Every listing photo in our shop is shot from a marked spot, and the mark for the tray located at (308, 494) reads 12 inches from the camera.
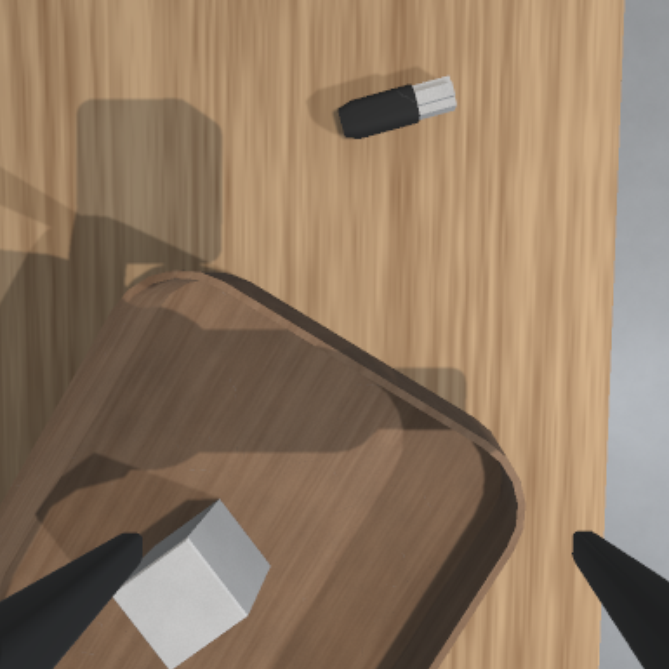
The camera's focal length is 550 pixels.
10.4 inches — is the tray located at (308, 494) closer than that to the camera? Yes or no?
no
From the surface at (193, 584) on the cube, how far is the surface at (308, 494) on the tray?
2.8 inches
